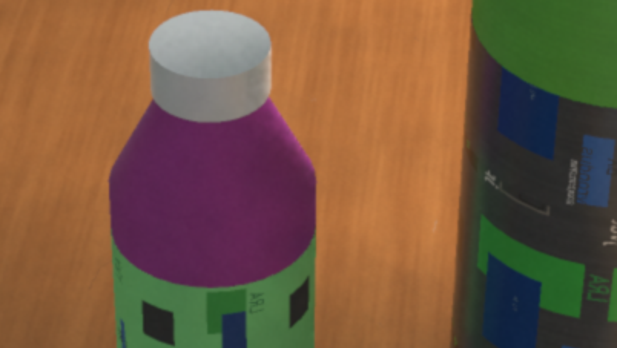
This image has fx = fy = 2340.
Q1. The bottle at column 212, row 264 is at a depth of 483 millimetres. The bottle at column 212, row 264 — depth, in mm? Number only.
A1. 483

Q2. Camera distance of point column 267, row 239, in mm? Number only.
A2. 484

